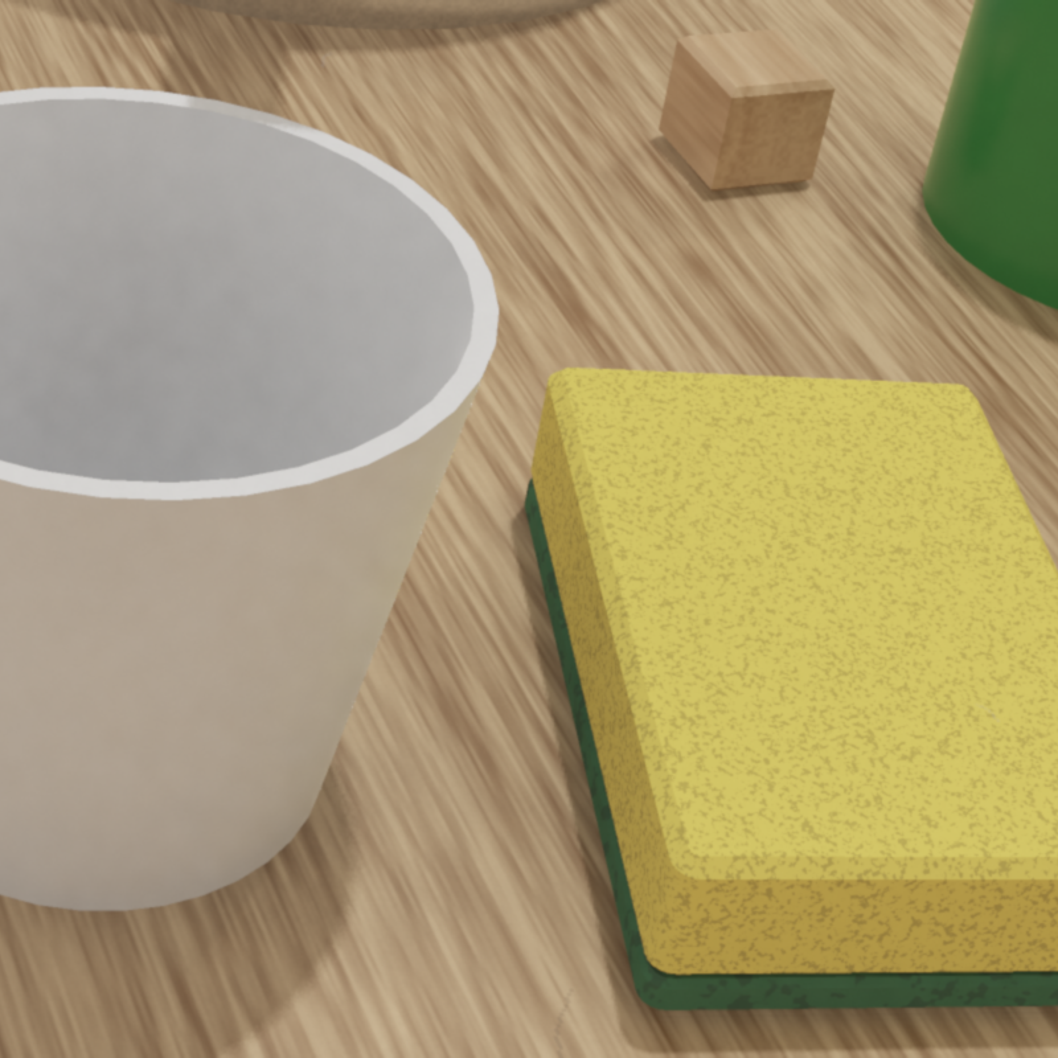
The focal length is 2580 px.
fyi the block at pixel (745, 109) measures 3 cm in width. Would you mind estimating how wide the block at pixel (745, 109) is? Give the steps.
Actual size = 3.0 cm (given)
So the width is 3.0 cm.
